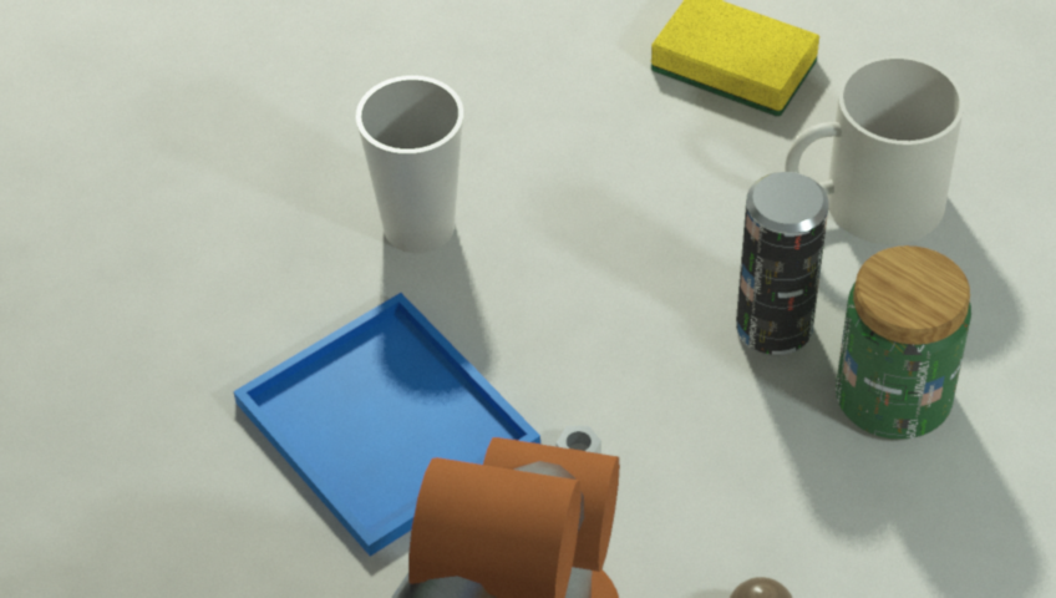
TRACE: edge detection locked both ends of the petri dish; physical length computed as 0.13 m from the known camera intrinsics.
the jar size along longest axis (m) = 0.13
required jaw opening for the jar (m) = 0.08
